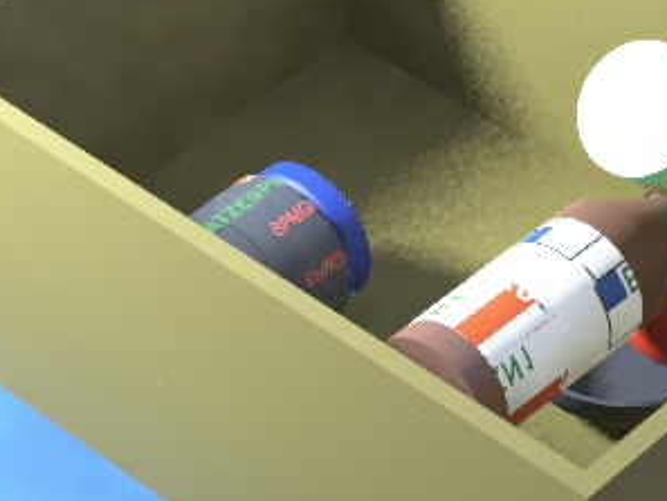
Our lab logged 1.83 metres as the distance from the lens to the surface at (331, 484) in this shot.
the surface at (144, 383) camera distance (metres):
1.9
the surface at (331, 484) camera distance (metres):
1.83
